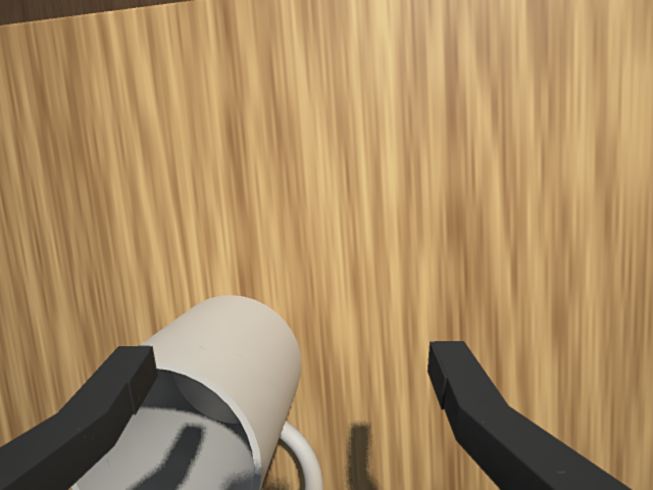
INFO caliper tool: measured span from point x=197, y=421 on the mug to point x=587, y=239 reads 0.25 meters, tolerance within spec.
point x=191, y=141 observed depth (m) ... 0.25
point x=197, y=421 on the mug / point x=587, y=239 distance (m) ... 0.25
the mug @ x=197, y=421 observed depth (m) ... 0.26
